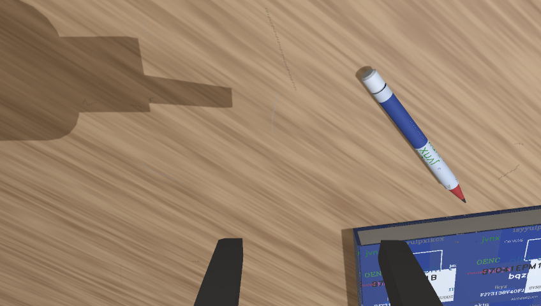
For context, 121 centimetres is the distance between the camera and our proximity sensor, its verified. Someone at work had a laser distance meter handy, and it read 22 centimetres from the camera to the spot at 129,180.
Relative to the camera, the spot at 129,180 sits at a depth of 22 centimetres.
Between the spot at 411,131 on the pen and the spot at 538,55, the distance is 7 centimetres.
